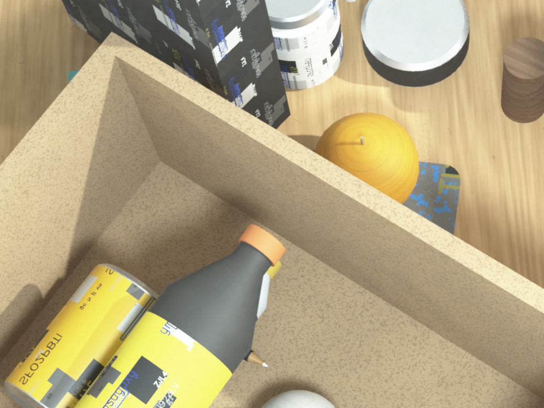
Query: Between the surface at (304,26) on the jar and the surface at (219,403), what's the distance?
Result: I'd say 0.283 m.
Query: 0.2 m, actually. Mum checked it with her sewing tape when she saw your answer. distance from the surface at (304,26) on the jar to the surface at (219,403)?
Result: I get 0.2 m.
